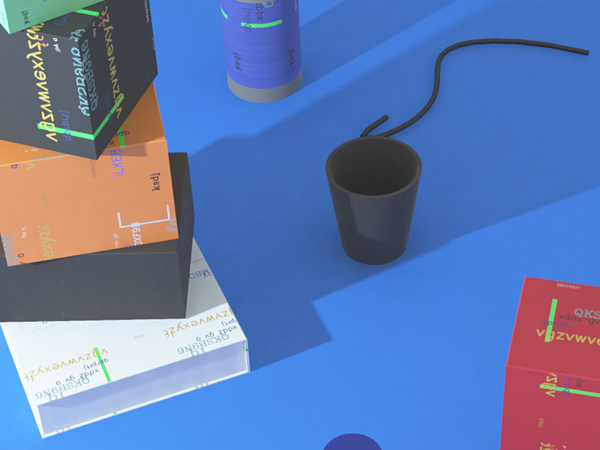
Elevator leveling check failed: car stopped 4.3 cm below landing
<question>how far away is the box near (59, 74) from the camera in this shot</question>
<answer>Around 98.8 cm.</answer>
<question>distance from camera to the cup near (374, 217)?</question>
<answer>Around 117.4 cm.</answer>
